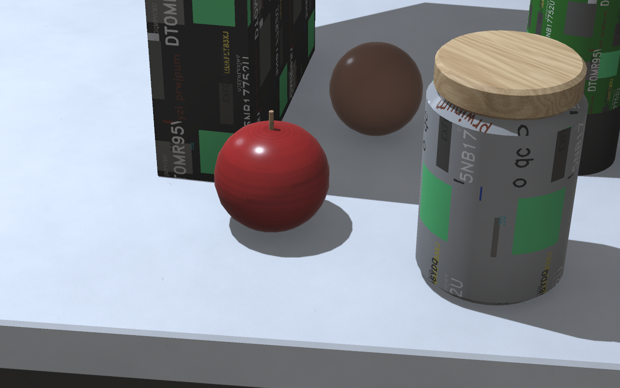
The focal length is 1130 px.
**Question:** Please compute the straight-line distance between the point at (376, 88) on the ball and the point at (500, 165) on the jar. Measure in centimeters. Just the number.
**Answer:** 17

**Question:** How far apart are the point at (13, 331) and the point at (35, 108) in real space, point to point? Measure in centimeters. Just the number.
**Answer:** 22.5

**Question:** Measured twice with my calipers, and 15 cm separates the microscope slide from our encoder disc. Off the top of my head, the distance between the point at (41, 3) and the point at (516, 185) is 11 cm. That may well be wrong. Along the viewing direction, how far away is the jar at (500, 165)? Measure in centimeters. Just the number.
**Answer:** 49.8

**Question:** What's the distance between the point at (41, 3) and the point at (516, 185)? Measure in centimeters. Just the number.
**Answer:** 49.9

